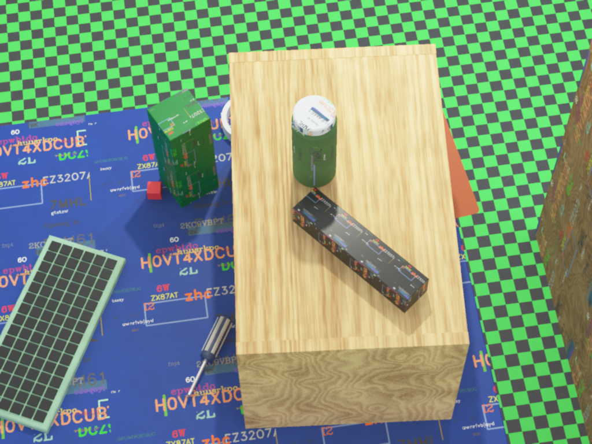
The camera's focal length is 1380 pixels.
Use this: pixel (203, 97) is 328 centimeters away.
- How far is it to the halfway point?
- 164 centimeters
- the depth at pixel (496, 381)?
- 292 centimeters
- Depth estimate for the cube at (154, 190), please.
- 231 centimeters
